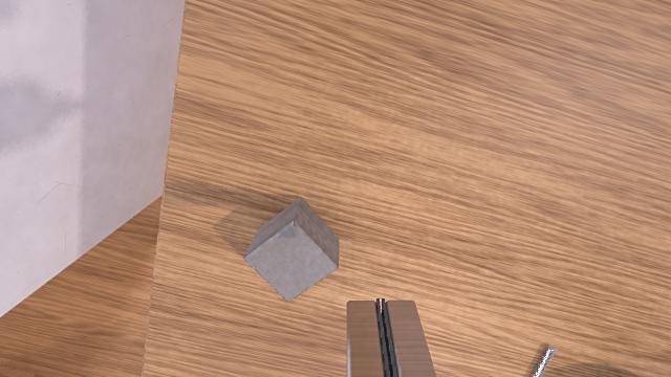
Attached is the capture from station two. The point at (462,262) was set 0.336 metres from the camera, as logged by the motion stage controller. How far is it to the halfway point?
0.168 metres

